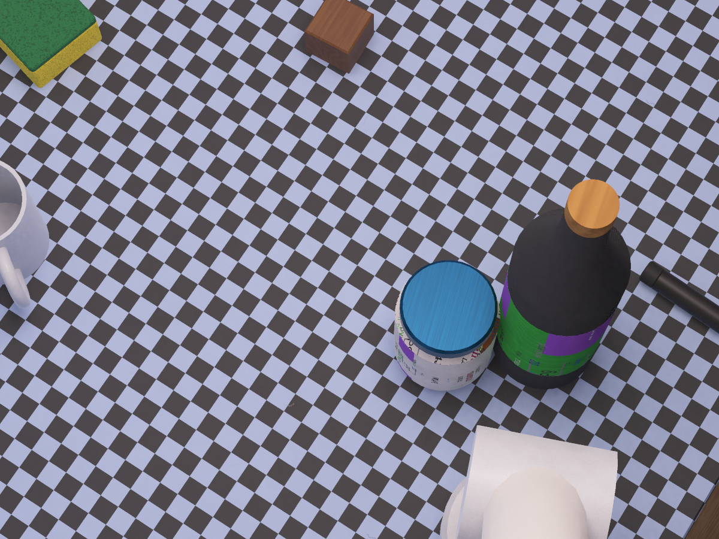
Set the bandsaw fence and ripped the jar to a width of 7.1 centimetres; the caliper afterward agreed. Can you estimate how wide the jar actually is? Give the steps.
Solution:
Physical size = 7.1 cm (as stated)
Answer: 7.1 cm
